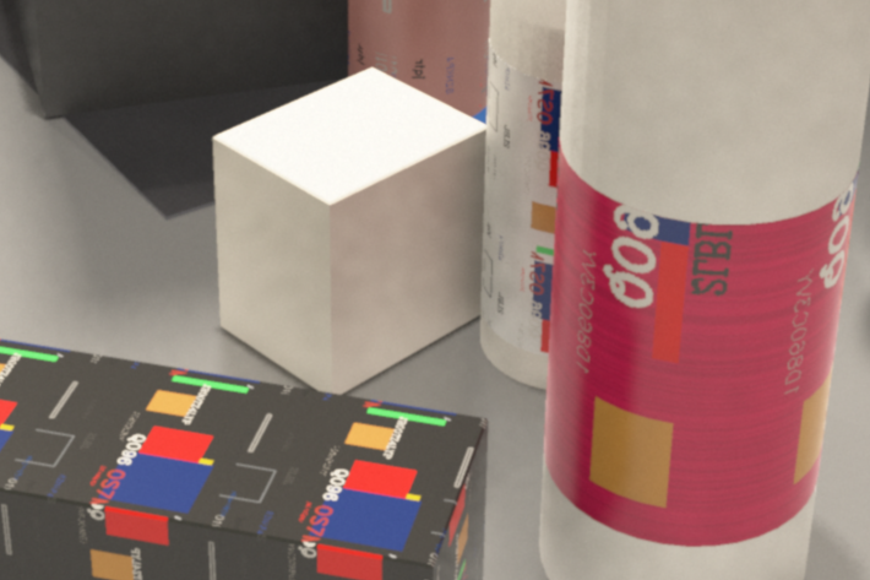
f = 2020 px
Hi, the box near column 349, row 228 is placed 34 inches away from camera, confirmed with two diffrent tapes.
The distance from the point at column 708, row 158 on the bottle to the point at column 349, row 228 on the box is 9.4 inches.
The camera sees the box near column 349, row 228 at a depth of 34 inches.
